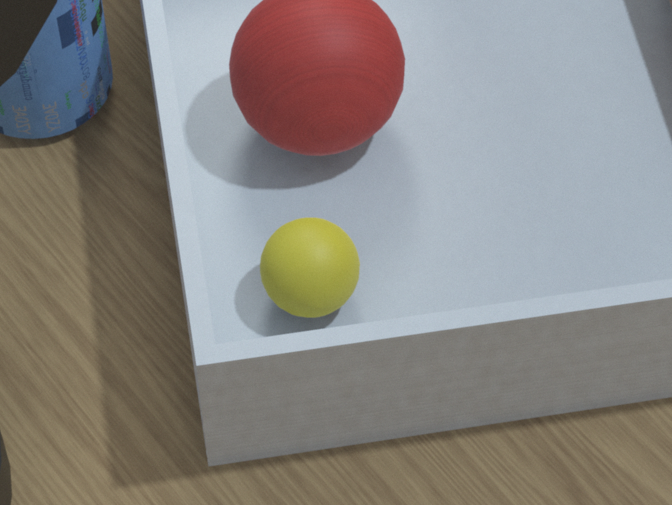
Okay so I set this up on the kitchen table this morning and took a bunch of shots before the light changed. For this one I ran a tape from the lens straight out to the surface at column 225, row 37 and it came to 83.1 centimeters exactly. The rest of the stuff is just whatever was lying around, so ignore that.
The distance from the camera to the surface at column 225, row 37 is 83.1 centimeters.
